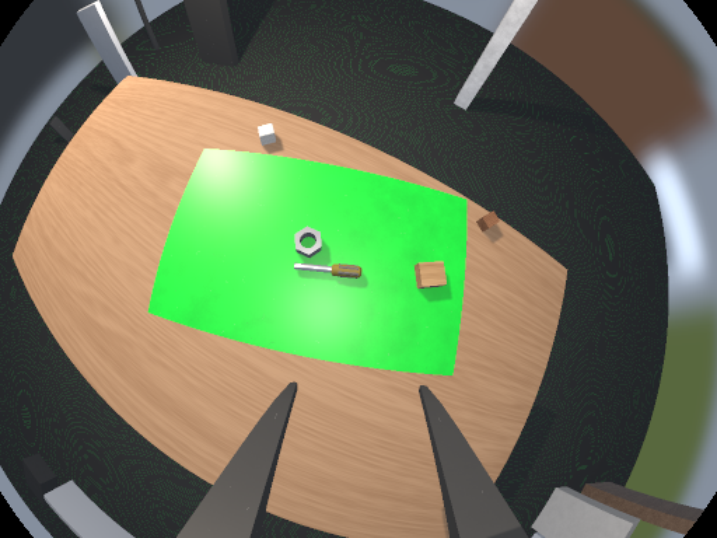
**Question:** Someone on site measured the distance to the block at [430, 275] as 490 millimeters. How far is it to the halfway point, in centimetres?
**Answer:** 24.5 centimeters

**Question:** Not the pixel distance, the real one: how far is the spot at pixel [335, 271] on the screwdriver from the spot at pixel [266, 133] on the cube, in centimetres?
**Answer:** approximately 34.5 centimeters

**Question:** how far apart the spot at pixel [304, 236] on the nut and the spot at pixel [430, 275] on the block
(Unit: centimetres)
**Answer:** approximately 25.2 centimeters

